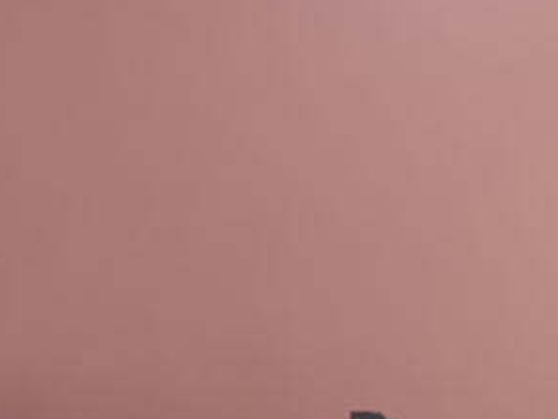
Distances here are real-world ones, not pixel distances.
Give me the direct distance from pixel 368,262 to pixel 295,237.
14mm
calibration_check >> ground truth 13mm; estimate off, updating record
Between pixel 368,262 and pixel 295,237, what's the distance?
13mm
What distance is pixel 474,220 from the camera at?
138mm
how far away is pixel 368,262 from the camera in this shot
133mm
